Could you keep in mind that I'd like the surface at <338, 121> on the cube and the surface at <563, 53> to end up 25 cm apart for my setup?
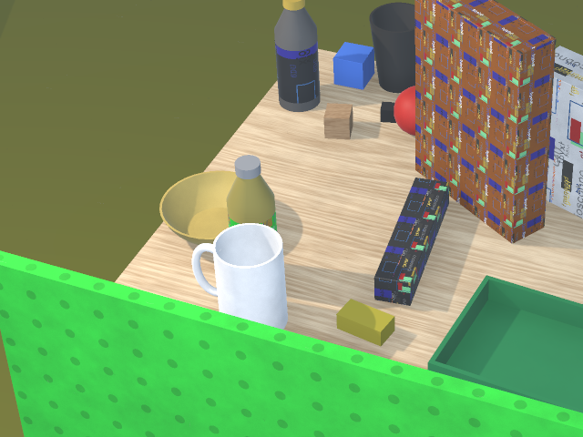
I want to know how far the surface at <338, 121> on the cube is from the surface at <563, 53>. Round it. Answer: ~34 cm
